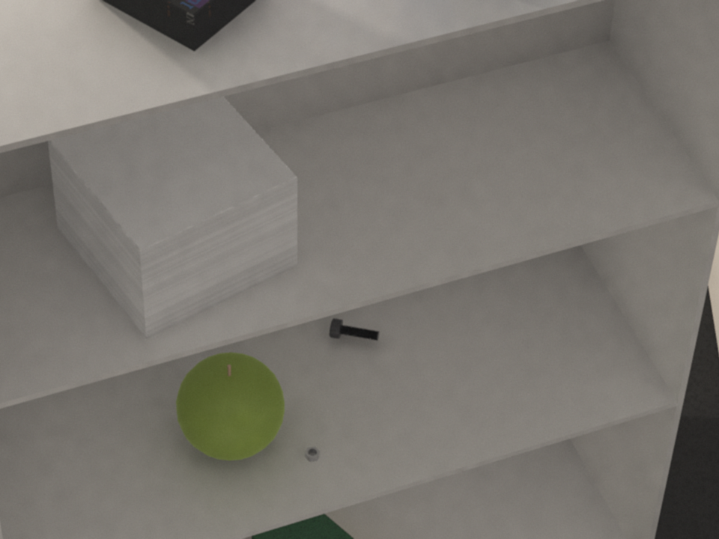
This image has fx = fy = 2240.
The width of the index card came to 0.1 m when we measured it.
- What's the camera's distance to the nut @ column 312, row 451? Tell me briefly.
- The camera is 1.64 m from the nut @ column 312, row 451.
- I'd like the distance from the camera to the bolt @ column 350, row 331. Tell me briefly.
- It's 1.71 m away.
